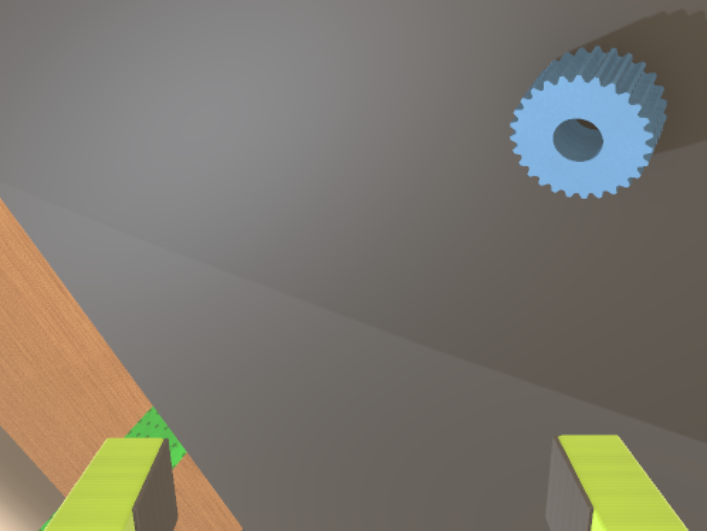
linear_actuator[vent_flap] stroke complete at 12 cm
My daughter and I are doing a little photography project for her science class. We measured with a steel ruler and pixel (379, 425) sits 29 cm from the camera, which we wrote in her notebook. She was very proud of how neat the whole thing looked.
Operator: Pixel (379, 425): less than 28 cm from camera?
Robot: No.
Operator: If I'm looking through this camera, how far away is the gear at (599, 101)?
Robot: 13.5 cm from the camera.
